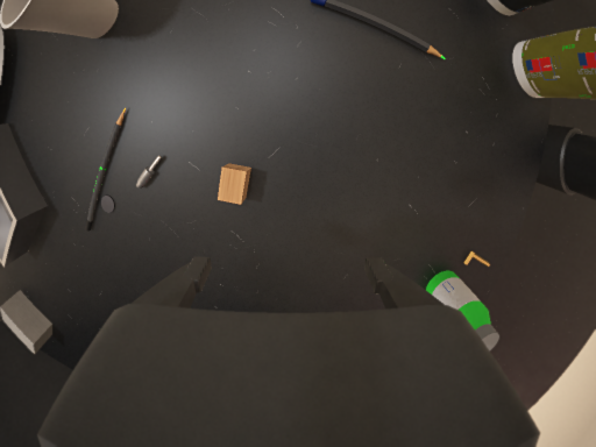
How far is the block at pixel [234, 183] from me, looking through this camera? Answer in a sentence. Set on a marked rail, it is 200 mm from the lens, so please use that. The block at pixel [234, 183] has a depth from the camera of 200 mm.
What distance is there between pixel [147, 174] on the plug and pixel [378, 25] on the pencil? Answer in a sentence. The segment joining pixel [147, 174] on the plug and pixel [378, 25] on the pencil has a length of 243 mm.
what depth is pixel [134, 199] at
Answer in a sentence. The scene depth at pixel [134, 199] is 226 mm.
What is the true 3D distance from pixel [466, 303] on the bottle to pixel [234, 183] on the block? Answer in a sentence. Taking depth into account, pixel [466, 303] on the bottle and pixel [234, 183] on the block are 236 mm apart.
